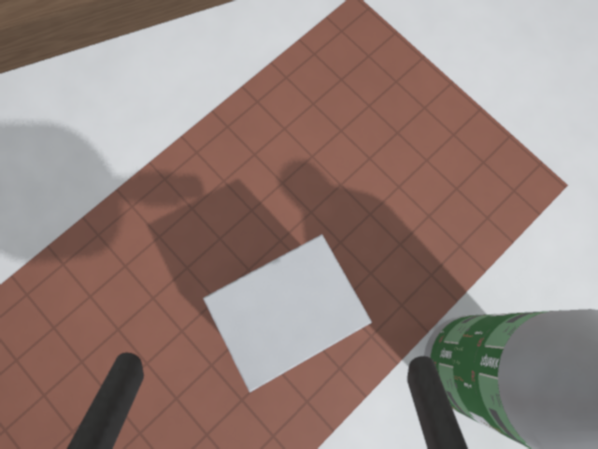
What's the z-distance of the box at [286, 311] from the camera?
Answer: About 24 centimetres from the camera.
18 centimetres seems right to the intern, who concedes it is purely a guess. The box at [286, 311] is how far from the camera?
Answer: 24 centimetres, roughly.
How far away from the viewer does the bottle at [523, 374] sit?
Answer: Estimated at 18.8 centimetres.
